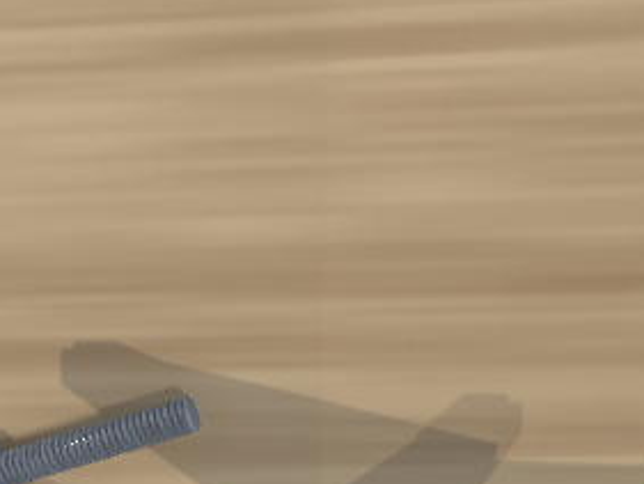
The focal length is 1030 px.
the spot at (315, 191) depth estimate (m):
0.151
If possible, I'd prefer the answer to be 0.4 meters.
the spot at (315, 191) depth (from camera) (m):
0.151
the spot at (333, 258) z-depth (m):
0.155
